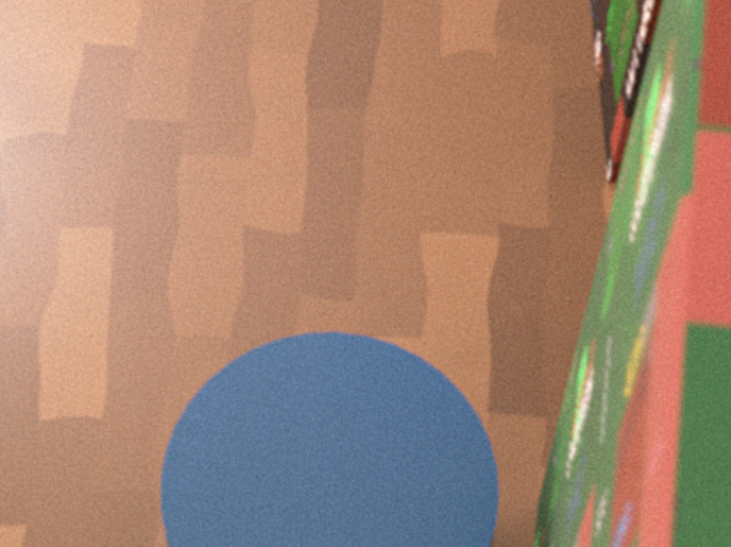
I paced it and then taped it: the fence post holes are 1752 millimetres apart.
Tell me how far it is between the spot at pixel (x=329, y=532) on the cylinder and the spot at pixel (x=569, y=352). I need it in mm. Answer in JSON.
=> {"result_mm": 81}
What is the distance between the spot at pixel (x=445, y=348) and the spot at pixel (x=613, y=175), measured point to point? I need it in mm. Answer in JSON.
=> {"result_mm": 42}
